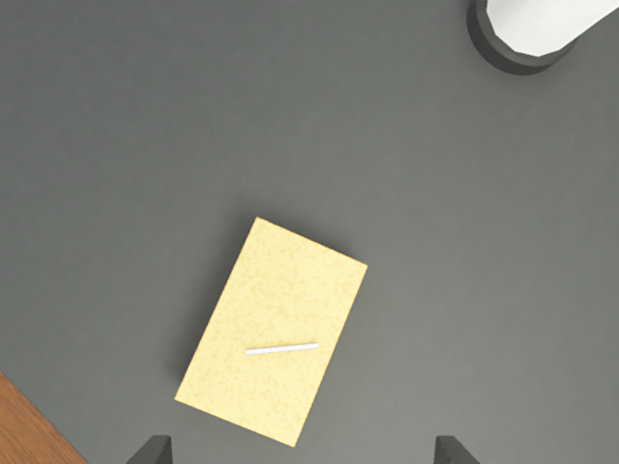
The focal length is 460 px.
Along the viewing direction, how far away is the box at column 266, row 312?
about 29.8 cm
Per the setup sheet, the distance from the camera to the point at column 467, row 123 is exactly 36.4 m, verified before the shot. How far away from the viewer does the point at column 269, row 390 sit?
about 29.3 cm
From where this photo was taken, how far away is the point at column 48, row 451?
about 112.4 cm
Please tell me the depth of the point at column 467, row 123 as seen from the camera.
That 36.4 m doesn't fit this picture. I'd estimate 36.4 cm.
